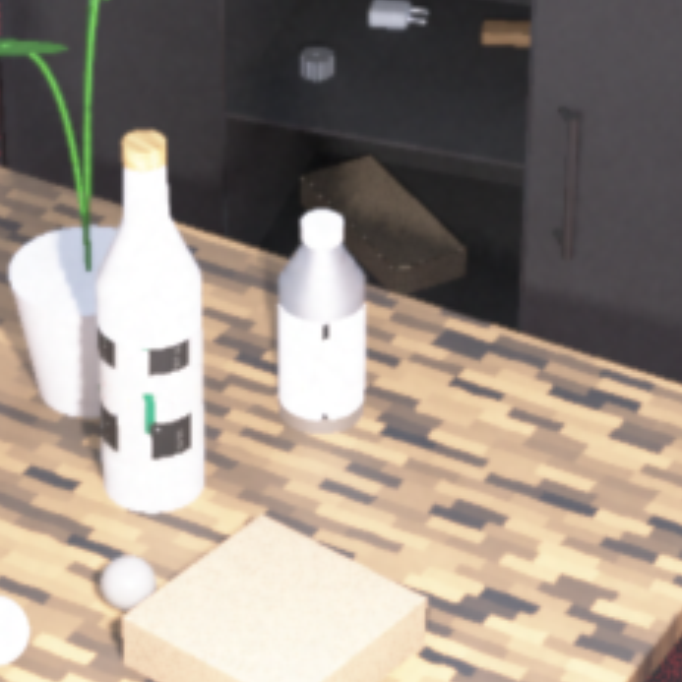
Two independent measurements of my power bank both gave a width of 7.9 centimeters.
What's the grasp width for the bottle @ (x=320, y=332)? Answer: Roughly 6 centimeters
